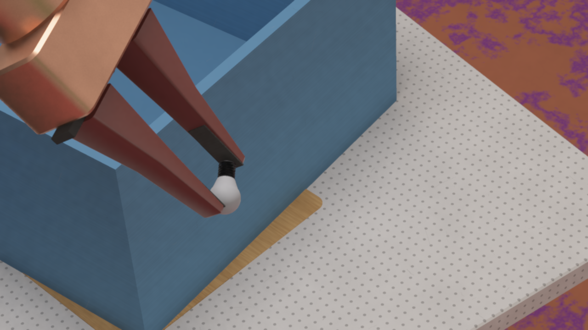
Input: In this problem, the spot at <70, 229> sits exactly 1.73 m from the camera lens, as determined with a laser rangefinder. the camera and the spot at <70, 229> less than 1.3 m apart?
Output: No
